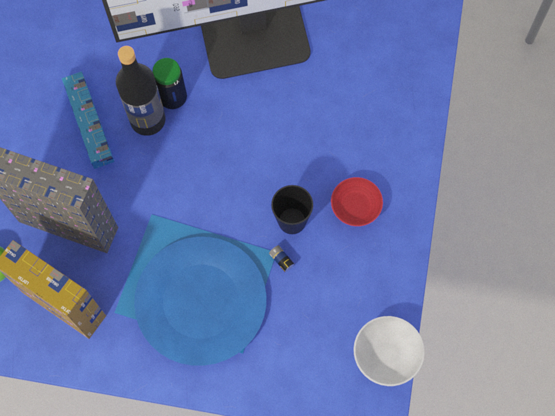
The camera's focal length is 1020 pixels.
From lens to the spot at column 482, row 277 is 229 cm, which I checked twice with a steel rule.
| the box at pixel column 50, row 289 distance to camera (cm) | 143 |
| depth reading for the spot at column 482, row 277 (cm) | 229 |
